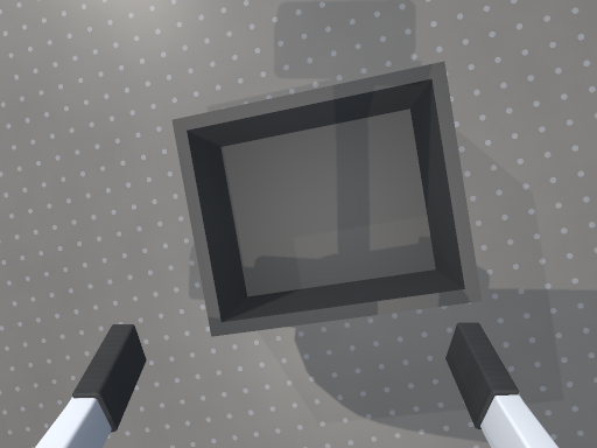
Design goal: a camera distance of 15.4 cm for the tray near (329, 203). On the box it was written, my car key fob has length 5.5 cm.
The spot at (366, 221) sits 17.9 cm from the camera.
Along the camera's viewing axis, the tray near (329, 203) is 18.1 cm out.
